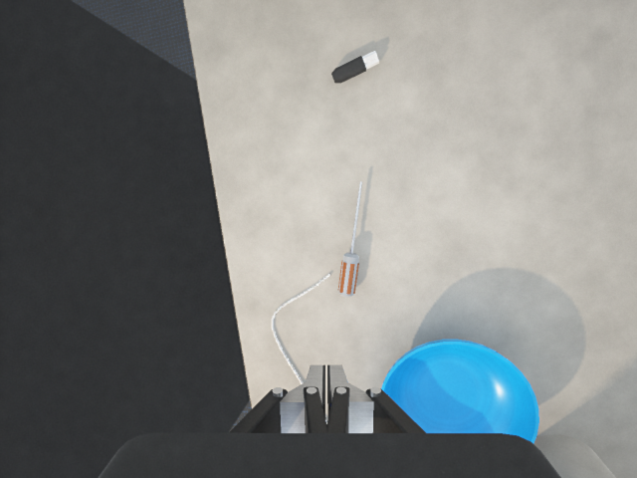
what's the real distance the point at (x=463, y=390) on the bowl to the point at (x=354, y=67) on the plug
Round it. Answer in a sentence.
They're about 0.38 meters apart.
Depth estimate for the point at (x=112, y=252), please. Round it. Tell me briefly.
About 0.69 meters from the camera.
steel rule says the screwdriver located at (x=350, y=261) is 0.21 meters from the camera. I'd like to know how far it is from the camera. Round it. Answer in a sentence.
It's 0.21 meters away.
